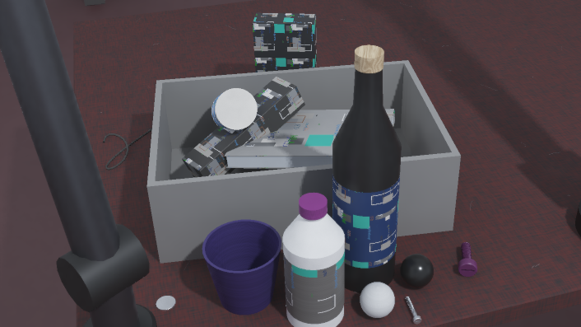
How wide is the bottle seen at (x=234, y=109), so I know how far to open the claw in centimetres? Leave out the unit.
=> 5.9
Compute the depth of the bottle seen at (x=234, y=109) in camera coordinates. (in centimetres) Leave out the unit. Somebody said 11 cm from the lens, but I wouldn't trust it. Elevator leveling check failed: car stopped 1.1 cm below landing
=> 95.6
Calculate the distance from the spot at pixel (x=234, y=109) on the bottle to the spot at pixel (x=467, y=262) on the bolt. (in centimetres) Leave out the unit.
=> 35.4
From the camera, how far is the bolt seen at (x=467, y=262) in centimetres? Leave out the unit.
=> 87.3
